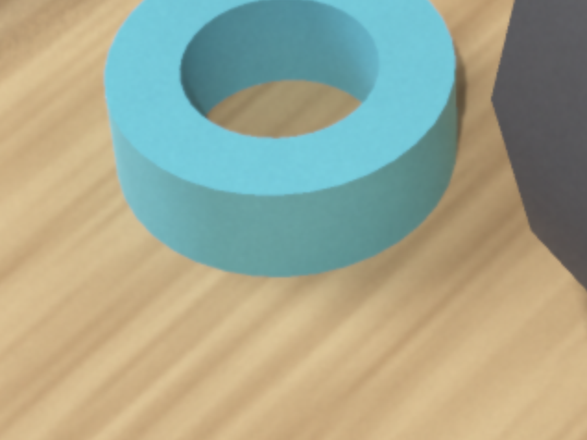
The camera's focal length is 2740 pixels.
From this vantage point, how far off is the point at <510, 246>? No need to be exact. 0.43 metres.
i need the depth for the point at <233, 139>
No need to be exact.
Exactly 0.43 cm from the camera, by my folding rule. I think there's been a mix-up: it looks like 0.43 metres, not 0.43 cm.
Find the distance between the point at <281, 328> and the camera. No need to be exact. 0.43 metres.
